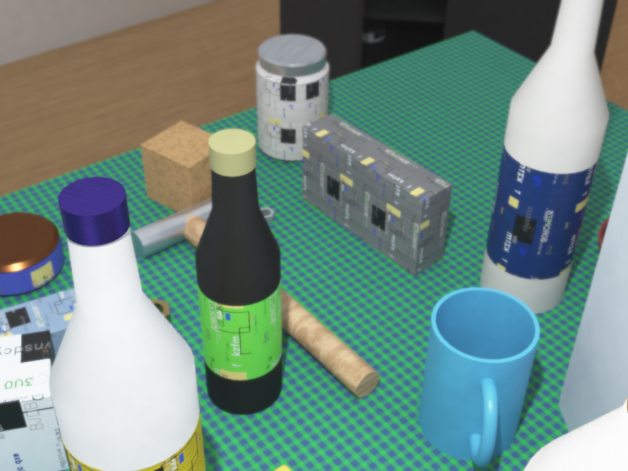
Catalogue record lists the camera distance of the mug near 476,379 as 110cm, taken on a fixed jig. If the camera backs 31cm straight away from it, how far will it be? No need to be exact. 141cm
